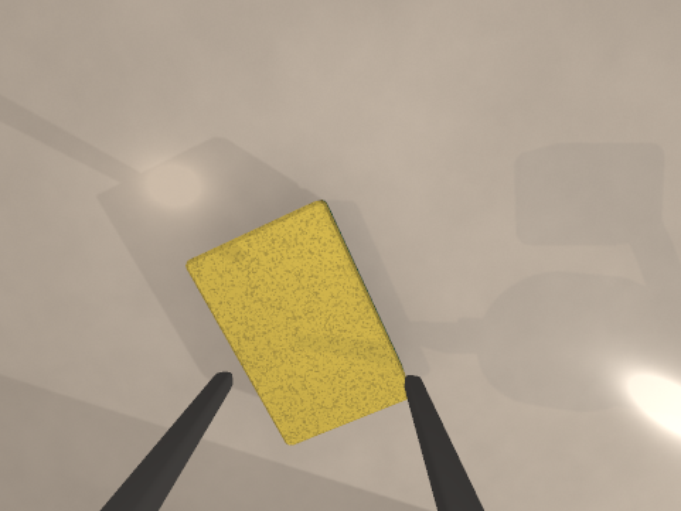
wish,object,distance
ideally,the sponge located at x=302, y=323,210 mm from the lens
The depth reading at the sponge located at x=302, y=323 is 142 mm.
